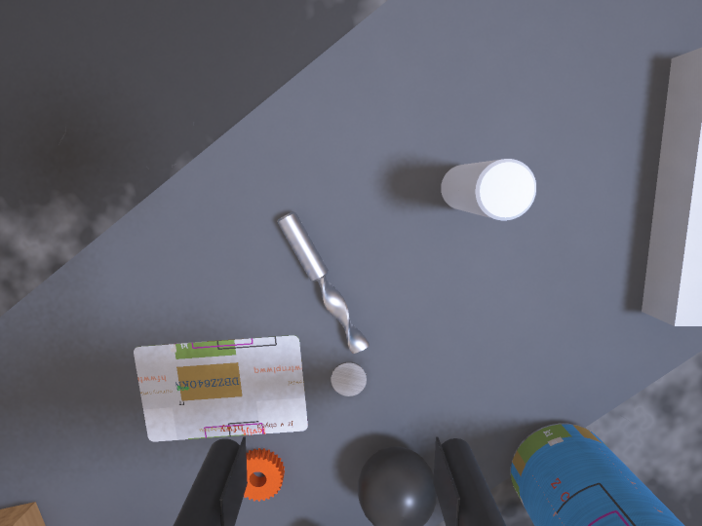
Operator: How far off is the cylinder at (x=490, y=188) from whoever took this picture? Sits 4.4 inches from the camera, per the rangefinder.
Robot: Measured from the camera, the cylinder at (x=490, y=188) is 4.4 inches away.
